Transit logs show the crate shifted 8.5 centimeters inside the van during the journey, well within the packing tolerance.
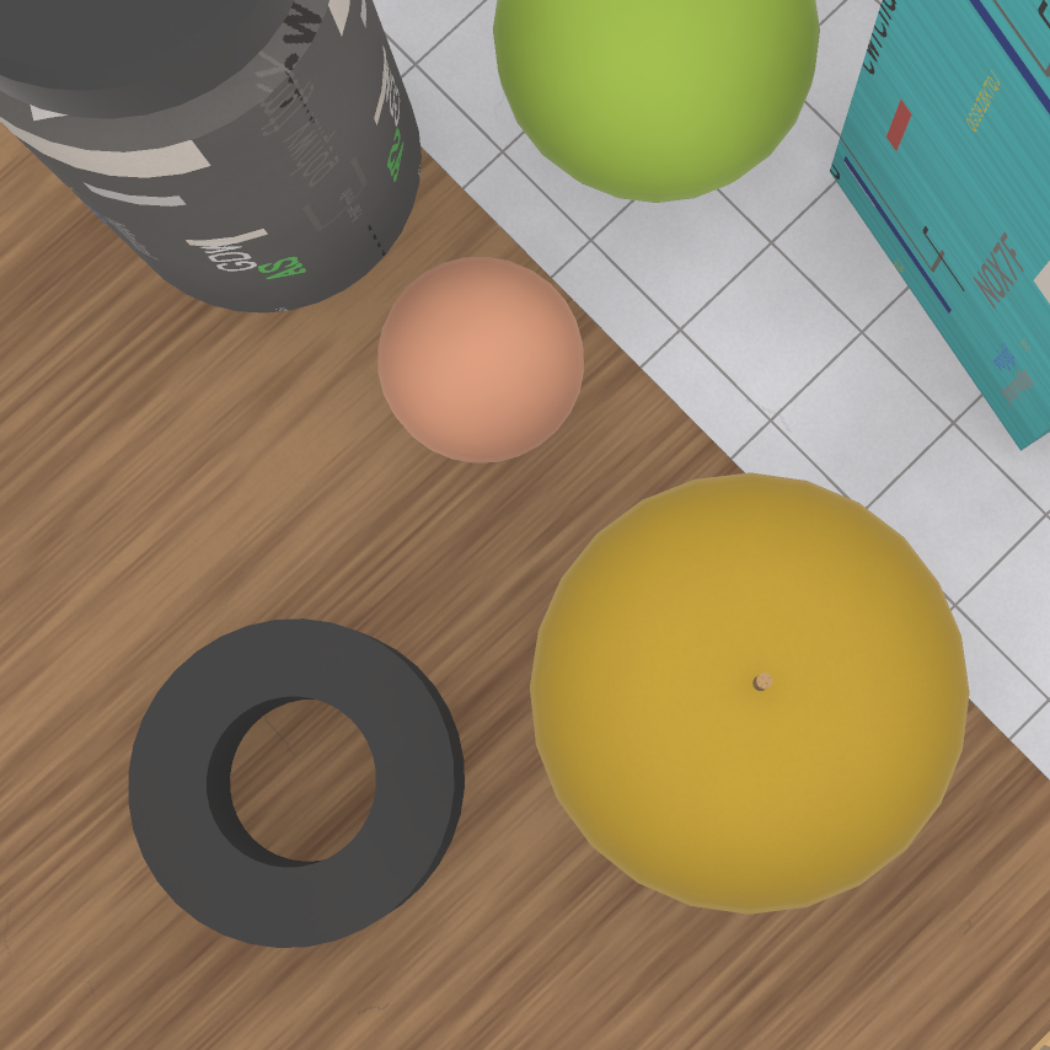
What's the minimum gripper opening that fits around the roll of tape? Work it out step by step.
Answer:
Distance ~ 33.5 cm
Edges: (150, 870), (438, 692)
Span in the image = sqrt((438 - 150)**2 + (870 - 692)**2) = 339 px
Focal length ~ 1780 px
Real span = distance * span in the image / focal length = 33.5 * 339 / 1780 = 6.4 cm
